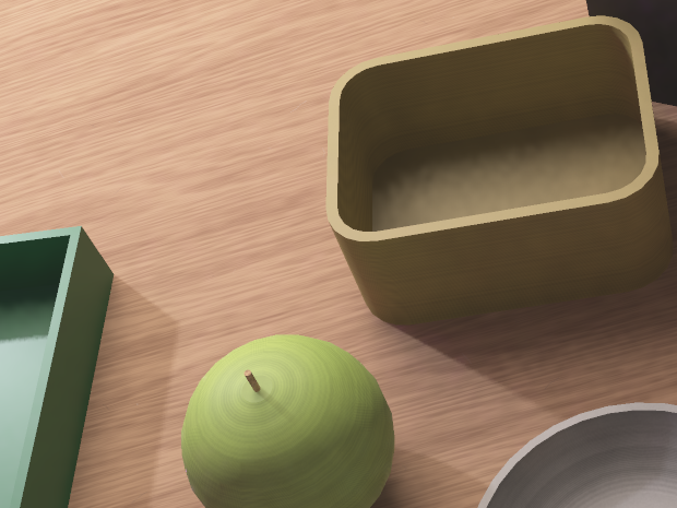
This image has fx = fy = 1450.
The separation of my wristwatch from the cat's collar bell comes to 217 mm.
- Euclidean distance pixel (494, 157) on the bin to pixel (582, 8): 94 mm
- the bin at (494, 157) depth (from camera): 617 mm
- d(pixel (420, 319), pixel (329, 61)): 164 mm
